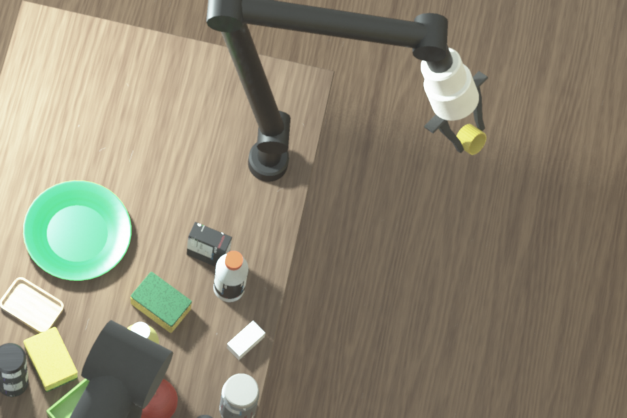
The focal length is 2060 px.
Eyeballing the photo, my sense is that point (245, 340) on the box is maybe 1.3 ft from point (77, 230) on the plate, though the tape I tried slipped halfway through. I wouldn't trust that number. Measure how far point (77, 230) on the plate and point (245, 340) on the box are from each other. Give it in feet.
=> approx. 1.2 ft
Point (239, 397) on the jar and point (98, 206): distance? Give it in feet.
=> approx. 1.5 ft
